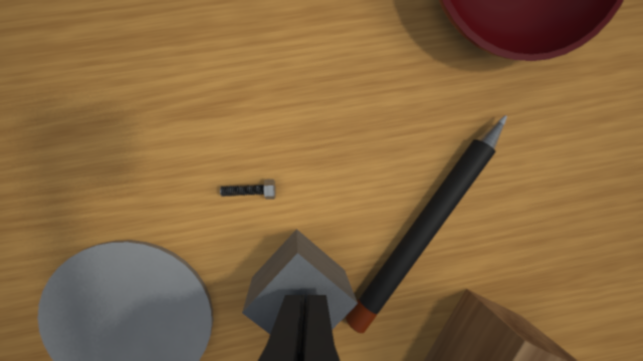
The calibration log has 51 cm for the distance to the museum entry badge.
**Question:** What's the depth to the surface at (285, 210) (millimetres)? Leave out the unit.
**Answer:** 176

